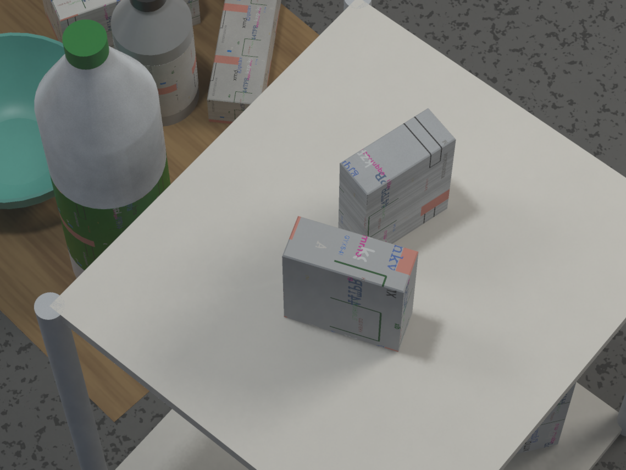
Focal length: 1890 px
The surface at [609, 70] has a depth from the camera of 1.63 metres.
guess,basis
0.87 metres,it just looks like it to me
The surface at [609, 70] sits 1.63 metres from the camera.
